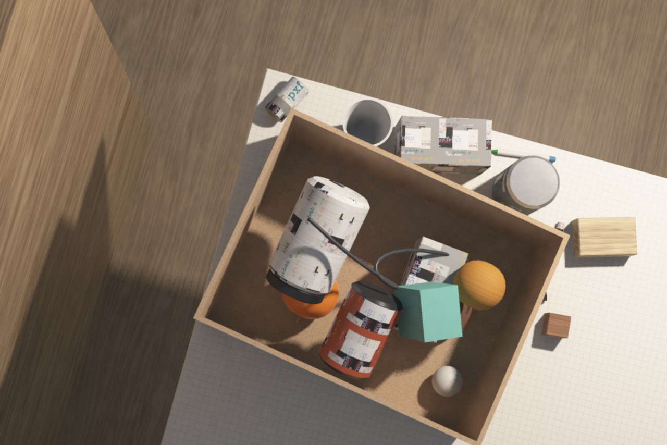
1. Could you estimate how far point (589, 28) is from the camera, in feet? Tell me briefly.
Point (589, 28) sits about 8.5ft away.
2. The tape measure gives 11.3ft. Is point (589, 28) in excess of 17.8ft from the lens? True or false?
false
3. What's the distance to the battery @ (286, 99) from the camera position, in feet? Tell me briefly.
7.1ft.
